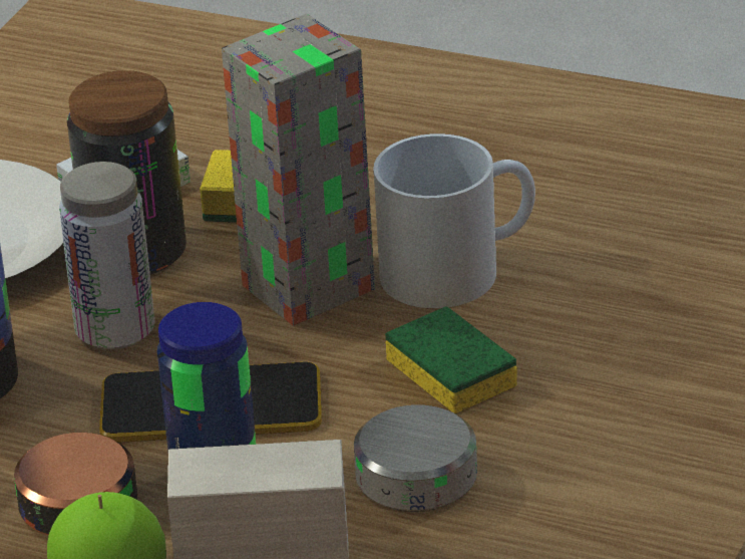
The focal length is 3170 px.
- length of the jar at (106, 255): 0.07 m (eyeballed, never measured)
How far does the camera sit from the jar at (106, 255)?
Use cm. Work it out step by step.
True size ≈ 14.2 cm
Endpoints: (96, 163), (116, 348)
Apparent size = √((116 − 96)² + (348 − 163)²) = 186 px
Distance = focal length × true size ÷ apparent size = 3170 × 14.2 ÷ 186 = 242.0 cm
